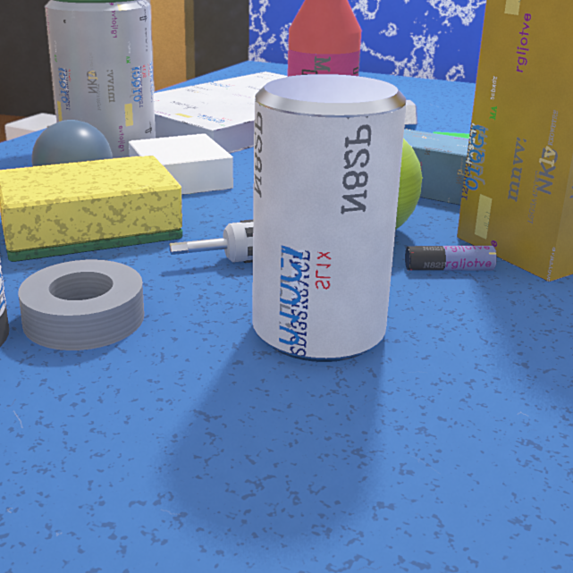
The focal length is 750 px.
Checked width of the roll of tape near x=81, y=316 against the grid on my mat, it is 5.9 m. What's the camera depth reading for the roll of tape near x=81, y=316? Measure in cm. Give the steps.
5.9 m can't be right, so I'll go by the picture.
True size: about 5.9 cm
Endpoints: (20, 312), (143, 297)
Size in pixels = sqrt((143 - 20)^2 + (312 - 297)^2) = 124 px
Distance = focal length * true size / size in pixels = 750 * 5.9 / 124 = 35.7 cm
